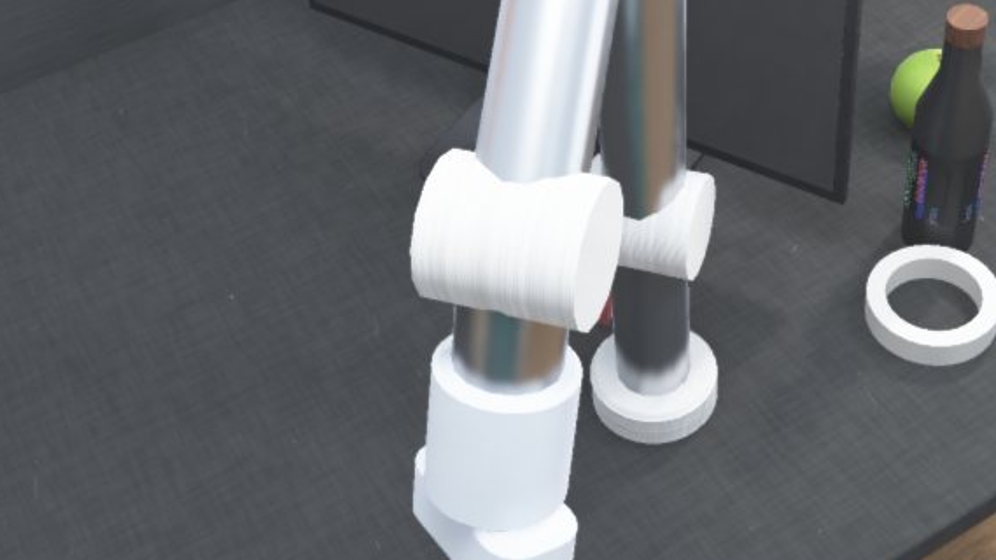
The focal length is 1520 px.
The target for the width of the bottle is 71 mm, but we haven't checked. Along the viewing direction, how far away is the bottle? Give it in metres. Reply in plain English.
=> Relative to the camera, the bottle sits at a depth of 1.16m.
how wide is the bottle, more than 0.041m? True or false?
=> True
